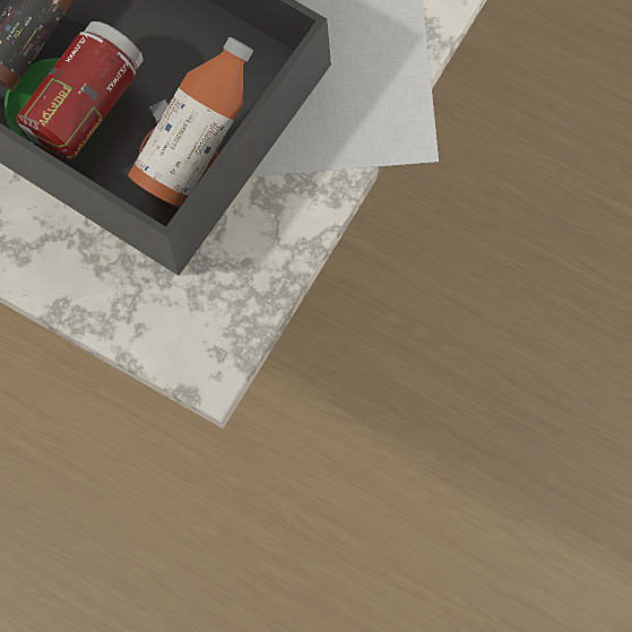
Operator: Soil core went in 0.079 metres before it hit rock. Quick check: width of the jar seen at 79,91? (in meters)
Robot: 0.08
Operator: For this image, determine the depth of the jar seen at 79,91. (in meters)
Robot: 2.62
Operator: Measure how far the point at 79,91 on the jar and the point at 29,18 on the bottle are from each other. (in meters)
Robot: 0.11
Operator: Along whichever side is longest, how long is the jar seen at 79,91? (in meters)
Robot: 0.15
